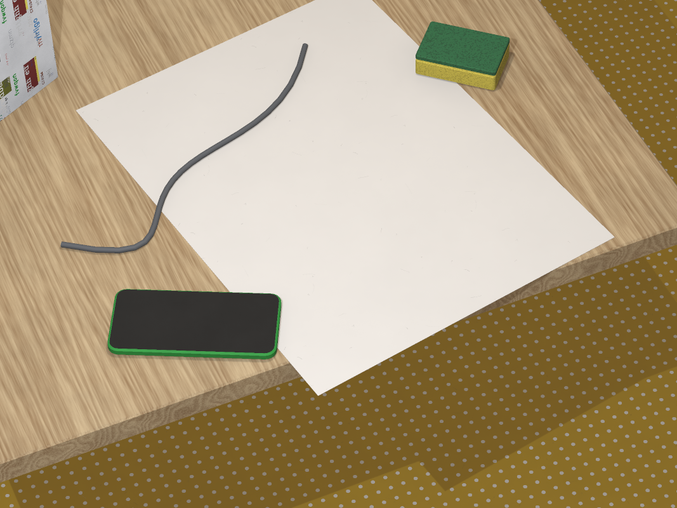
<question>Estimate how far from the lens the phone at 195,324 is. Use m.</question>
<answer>2.14</answer>
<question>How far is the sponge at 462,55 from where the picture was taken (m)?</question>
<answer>2.35</answer>
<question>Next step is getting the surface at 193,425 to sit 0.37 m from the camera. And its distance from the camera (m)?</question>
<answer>2.92</answer>
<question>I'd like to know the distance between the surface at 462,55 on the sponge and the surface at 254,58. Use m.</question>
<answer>0.22</answer>
